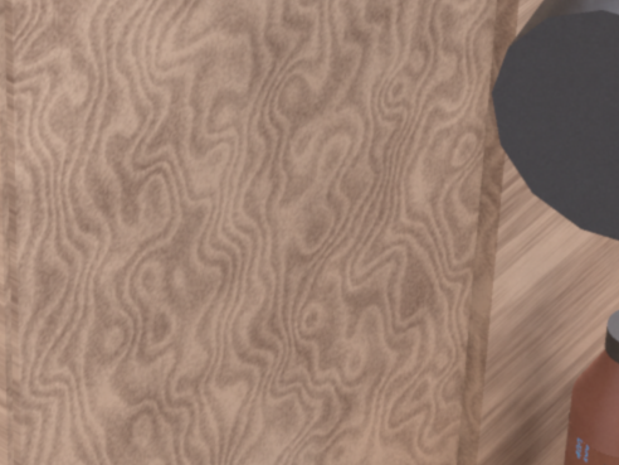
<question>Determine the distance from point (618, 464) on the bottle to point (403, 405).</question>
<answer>Approx. 0.12 meters</answer>
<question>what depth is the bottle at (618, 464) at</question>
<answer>Approx. 1.69 meters</answer>
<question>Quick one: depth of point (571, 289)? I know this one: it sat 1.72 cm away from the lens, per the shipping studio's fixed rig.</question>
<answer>That 1.72 cm doesn't fit this picture. I'd estimate 1.72 meters.</answer>
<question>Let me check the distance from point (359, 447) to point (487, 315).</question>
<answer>Approx. 0.09 meters</answer>
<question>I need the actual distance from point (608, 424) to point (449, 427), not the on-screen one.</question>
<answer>Approx. 0.08 meters</answer>
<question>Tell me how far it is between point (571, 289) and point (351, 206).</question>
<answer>Approx. 0.23 meters</answer>
